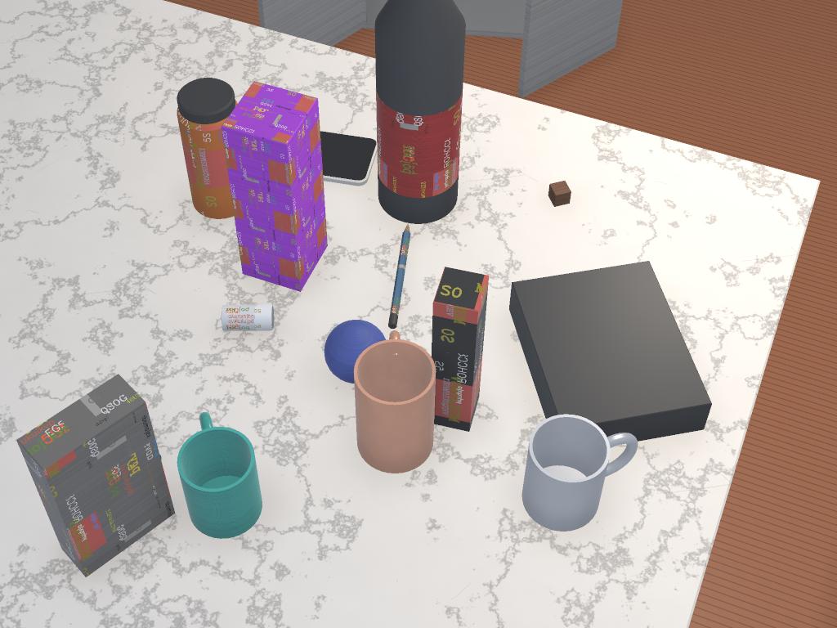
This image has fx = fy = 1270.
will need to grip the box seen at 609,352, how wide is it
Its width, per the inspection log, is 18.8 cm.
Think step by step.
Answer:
Actual span ≈ 18.8 cm (your figure)
So the width is 18.8 cm.
